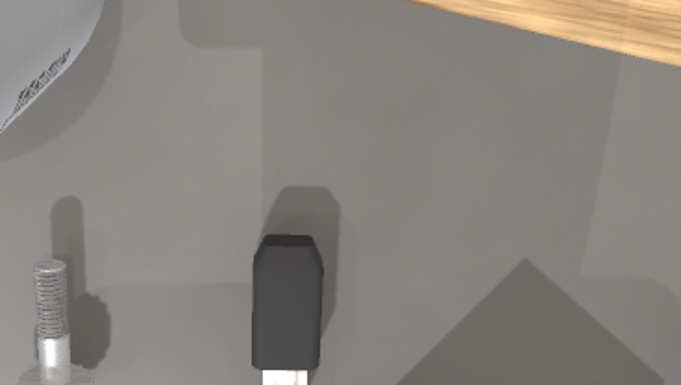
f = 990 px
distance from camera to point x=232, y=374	26.6 centimeters
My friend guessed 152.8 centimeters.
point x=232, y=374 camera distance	26.6 centimeters
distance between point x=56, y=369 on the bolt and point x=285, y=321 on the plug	6 centimeters
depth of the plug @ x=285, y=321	24.8 centimeters
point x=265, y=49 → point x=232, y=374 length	8.8 centimeters
